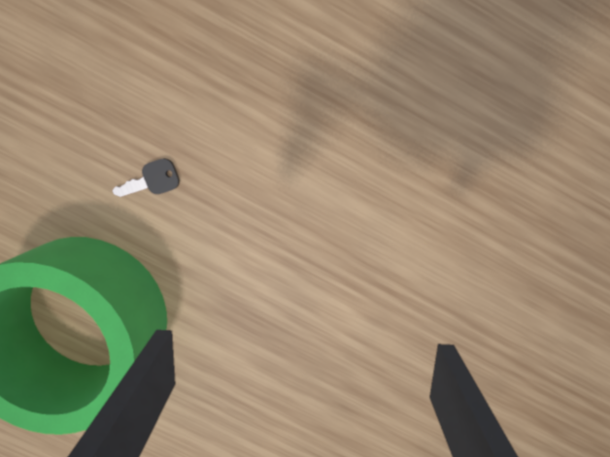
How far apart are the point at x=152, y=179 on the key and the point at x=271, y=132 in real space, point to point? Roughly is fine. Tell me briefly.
About 7 centimetres apart.
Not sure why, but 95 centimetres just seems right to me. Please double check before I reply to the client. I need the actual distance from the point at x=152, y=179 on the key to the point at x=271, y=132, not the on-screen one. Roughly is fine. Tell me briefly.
Looks like 7 centimetres.
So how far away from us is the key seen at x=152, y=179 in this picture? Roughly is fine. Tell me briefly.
Looks like 24 centimetres.
